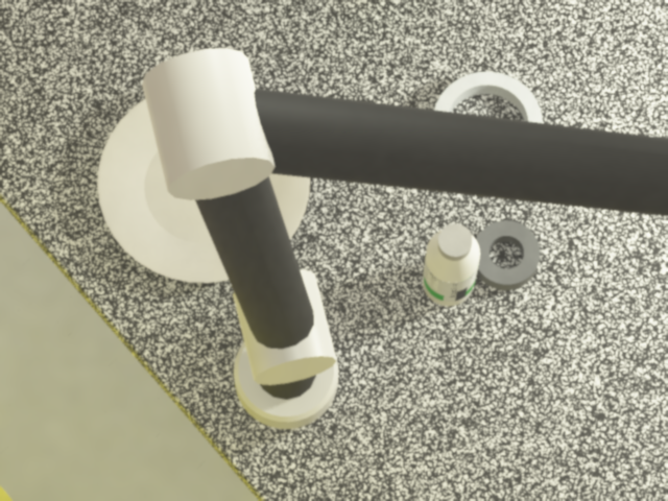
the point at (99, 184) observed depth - 2.5 m
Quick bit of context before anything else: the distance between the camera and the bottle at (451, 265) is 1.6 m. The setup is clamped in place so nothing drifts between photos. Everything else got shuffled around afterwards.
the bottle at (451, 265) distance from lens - 1.6 m
